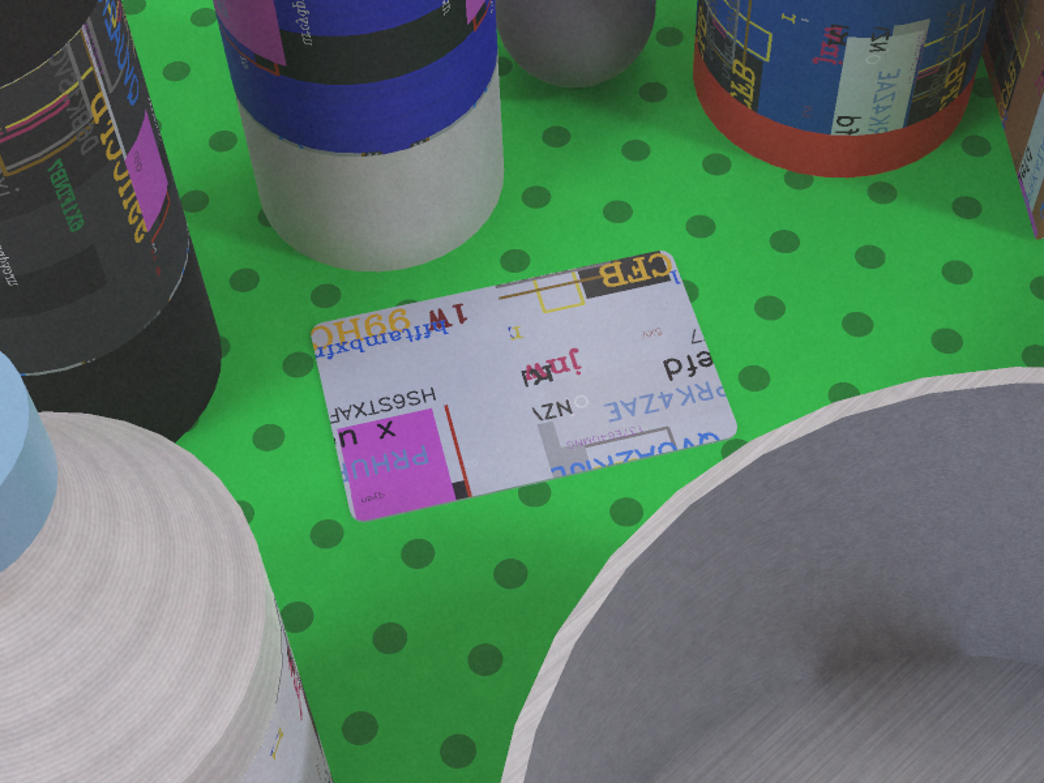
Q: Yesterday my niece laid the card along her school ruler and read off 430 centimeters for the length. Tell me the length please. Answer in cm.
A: About 8.5 centimeters, going by the photo. Is 430 centimeters a typo?
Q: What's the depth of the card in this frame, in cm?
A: 38.4 centimeters
